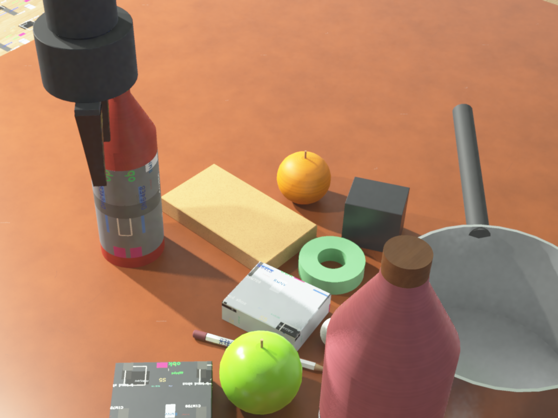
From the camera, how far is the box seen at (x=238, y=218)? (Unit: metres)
approximately 0.982 m
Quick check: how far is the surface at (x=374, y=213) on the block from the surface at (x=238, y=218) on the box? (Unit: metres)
approximately 0.152 m
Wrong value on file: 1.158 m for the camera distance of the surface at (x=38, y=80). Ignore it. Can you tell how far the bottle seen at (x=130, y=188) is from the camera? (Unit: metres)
approximately 0.877 m
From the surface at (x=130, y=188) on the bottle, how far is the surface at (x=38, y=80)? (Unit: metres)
approximately 0.425 m
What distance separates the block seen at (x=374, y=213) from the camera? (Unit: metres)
approximately 0.946 m
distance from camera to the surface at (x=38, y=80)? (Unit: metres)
approximately 1.223 m
